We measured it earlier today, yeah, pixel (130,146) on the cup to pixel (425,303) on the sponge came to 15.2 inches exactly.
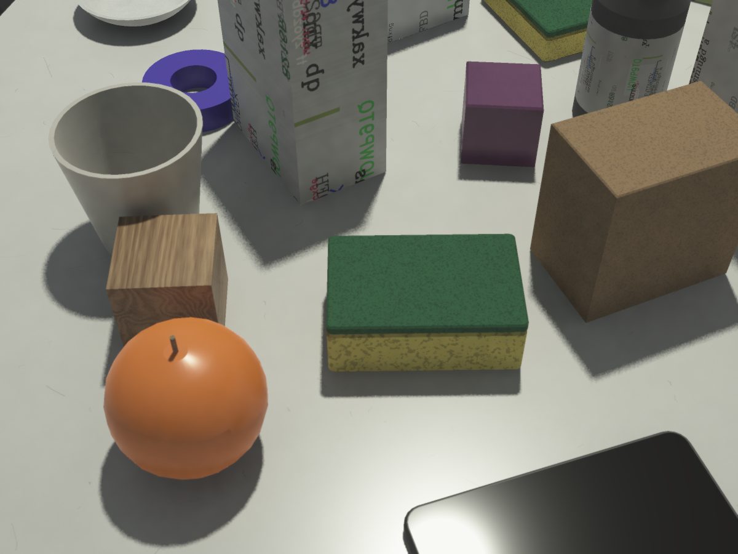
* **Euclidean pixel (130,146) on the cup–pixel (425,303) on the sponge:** 15.2 inches.
